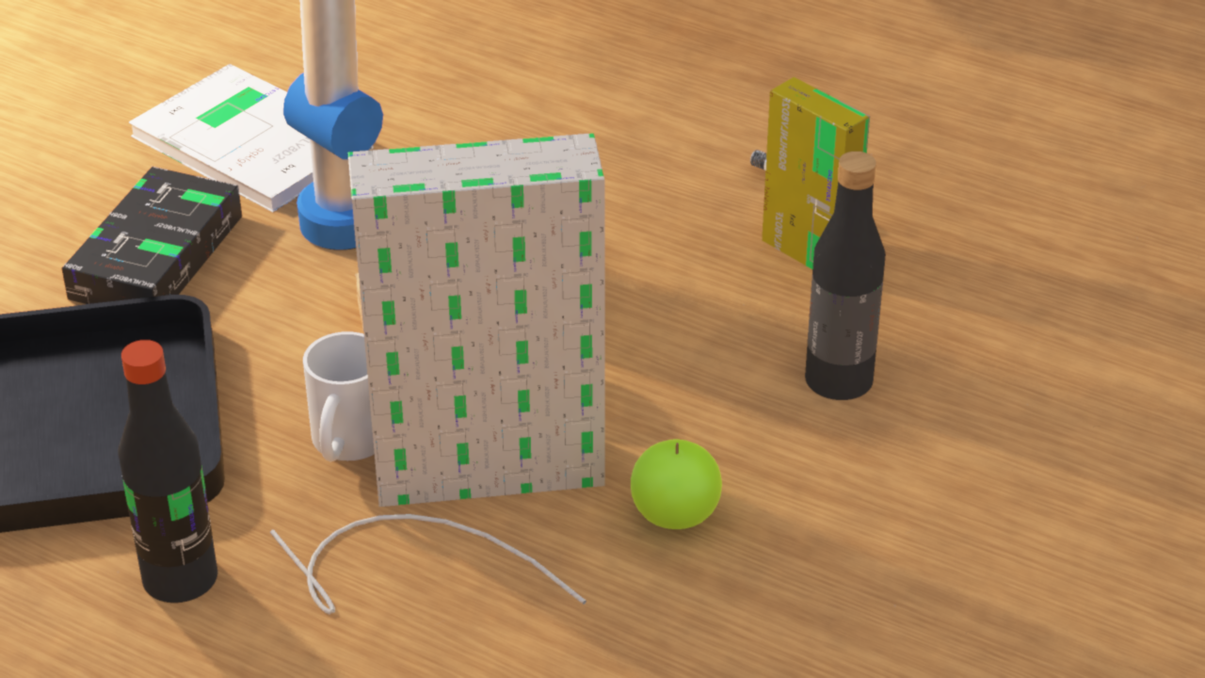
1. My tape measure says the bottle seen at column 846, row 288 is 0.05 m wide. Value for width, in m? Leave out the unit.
0.05
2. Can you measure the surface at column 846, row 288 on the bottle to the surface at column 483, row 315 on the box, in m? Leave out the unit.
0.28
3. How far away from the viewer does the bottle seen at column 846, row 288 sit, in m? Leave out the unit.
1.61
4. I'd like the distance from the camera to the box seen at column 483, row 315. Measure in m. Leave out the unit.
1.5
